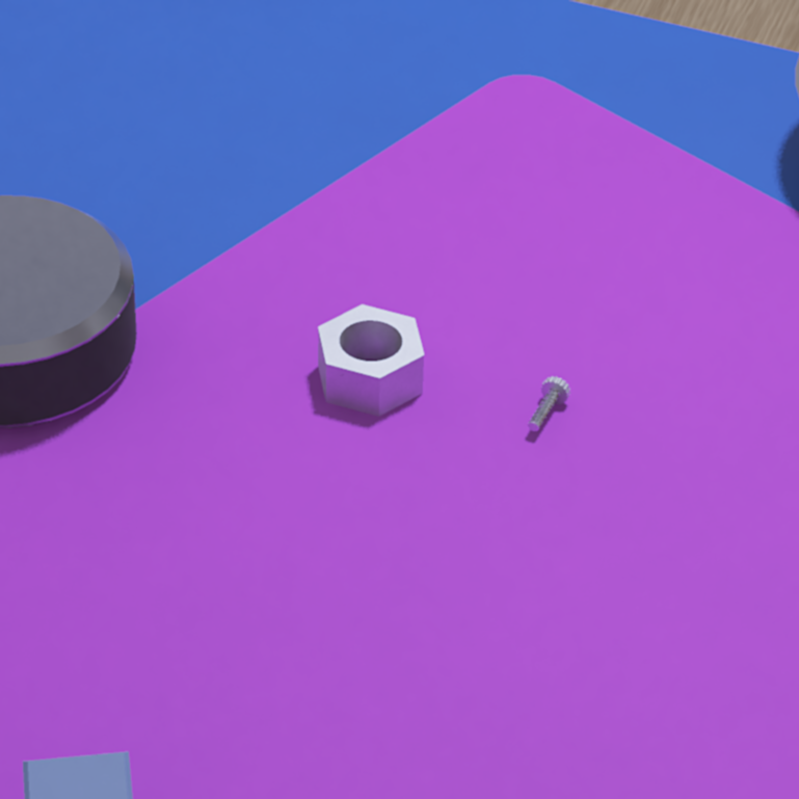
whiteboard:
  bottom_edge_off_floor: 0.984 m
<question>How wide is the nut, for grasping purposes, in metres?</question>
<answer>Approximately 0.034 meters.</answer>
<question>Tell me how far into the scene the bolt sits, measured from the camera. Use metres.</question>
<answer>Approximately 0.918 meters.</answer>
